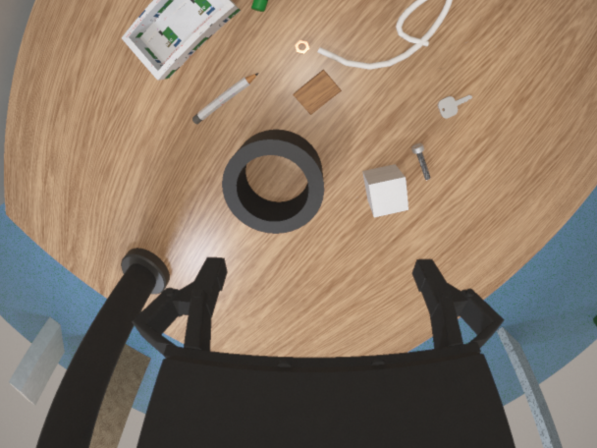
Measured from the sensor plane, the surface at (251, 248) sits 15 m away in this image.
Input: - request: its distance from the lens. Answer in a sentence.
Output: It looks closer to 15 inches, so I'd double-check that 15 m.
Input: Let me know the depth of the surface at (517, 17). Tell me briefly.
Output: Looks like 7.4 inches.
